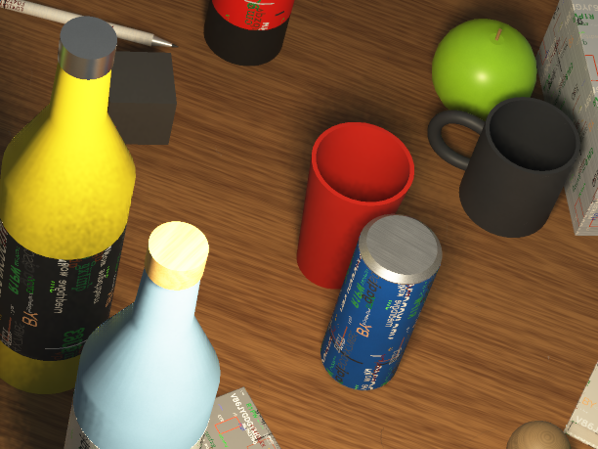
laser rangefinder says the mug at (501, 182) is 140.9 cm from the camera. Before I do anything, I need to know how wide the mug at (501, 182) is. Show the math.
Depth: about 140.9 cm (given)
Opposite edges: (459, 186), (575, 126)
Size in pixels = sqrt((575 - 459)^2 + (186 - 126)^2) = 131 px
Focal length: about 1980 px
Physical size = depth * size in pixels / focal length = 140.9 * 131 / 1980 = 9.3 cm
